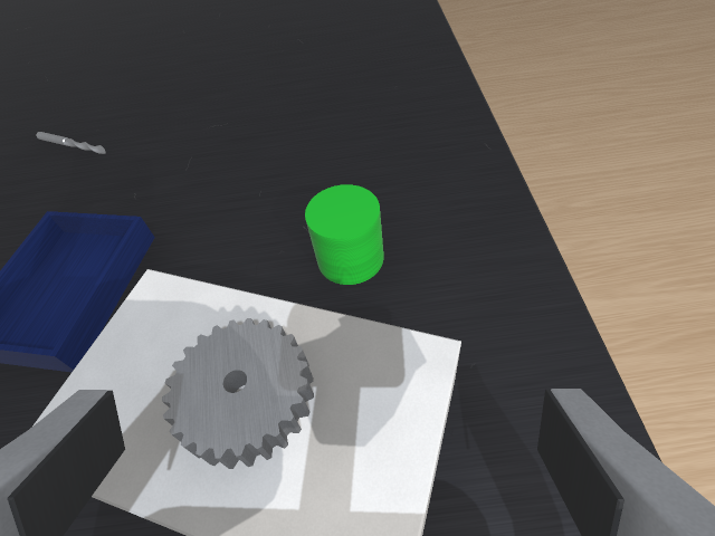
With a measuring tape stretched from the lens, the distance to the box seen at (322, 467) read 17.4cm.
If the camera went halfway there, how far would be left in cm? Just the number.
8.7
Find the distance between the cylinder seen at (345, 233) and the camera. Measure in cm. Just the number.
24.8
